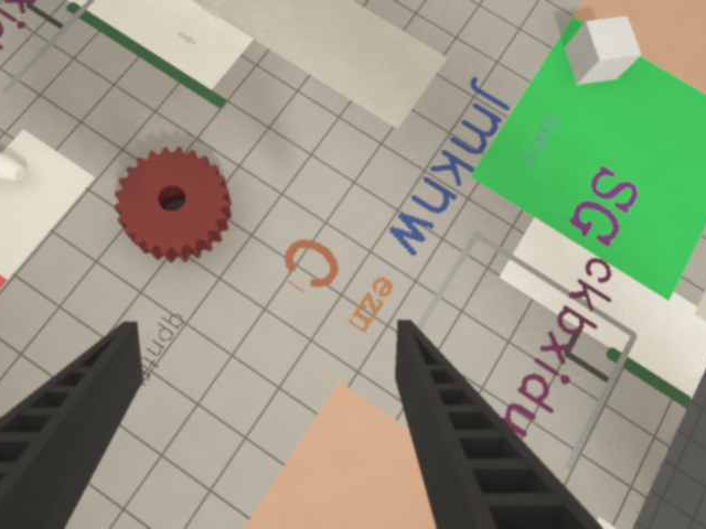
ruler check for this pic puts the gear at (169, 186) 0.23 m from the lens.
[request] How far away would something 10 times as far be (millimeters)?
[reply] 2300 millimetres
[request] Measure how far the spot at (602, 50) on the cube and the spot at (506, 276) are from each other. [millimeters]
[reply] 114 millimetres
